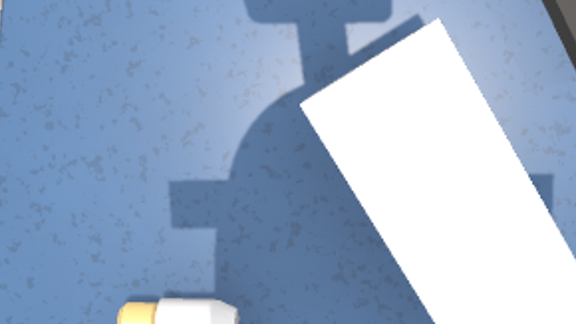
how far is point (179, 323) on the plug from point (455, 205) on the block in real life In the real scene, point (455, 205) on the block and point (179, 323) on the plug are separated by 10.8 centimetres, point to point.
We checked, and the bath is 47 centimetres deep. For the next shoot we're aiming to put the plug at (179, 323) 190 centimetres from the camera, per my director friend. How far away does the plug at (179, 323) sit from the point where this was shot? In camera coordinates, the plug at (179, 323) has a depth of 26.1 centimetres.
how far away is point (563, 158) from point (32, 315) In the real scene, point (32, 315) and point (563, 158) are separated by 20.1 centimetres, point to point.
